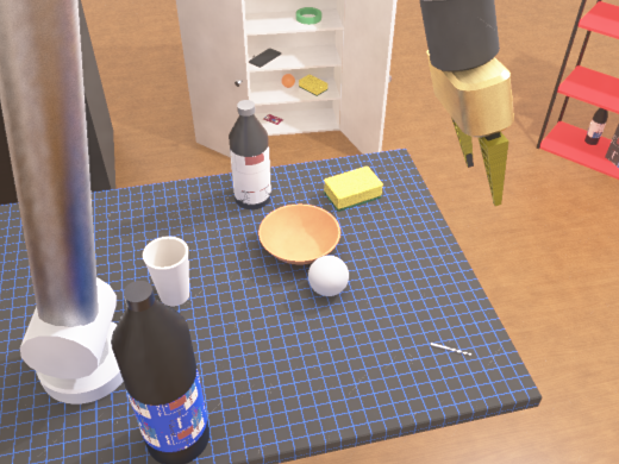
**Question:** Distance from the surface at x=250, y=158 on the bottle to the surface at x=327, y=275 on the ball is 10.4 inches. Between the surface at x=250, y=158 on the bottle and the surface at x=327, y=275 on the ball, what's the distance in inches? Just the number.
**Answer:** 10.4

